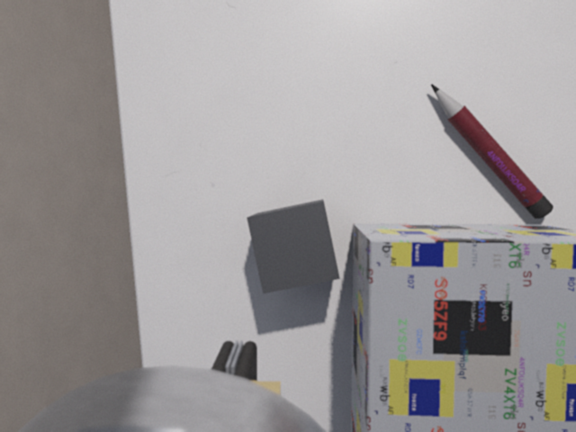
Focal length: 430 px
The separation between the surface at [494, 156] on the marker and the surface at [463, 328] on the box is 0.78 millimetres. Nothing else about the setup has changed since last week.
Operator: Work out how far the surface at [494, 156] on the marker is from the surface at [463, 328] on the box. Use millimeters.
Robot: About 117 millimetres, going by the photo. Is 0.78 millimetres a typo?
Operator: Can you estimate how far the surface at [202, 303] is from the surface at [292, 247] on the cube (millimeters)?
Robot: approximately 88 millimetres
